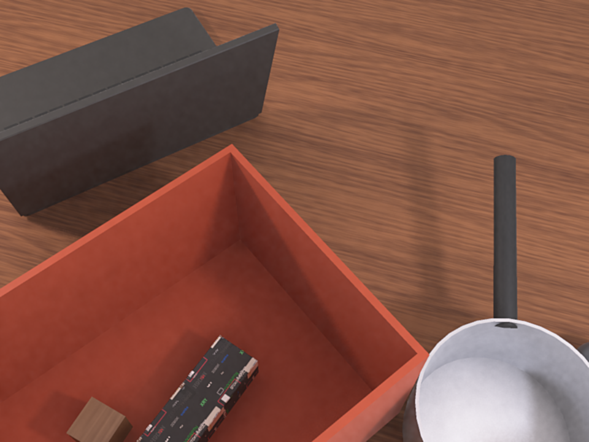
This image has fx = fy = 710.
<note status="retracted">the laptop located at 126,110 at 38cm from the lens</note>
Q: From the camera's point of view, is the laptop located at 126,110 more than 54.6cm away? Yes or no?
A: yes
